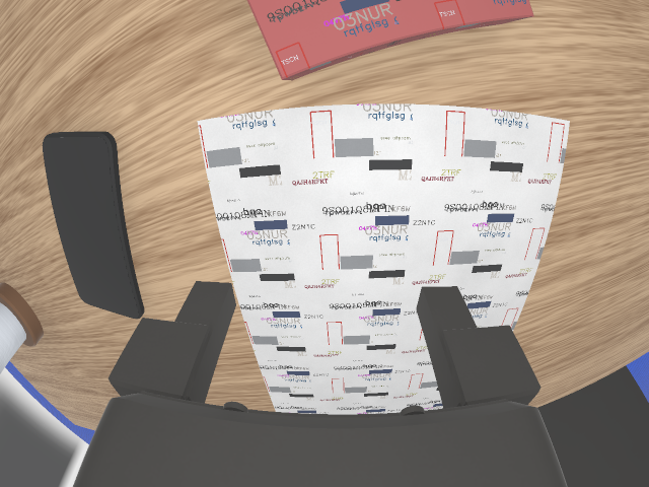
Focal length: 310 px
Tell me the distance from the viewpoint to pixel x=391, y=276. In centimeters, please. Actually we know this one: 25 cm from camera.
25 cm
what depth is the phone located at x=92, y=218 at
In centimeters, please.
roughly 22.1 cm
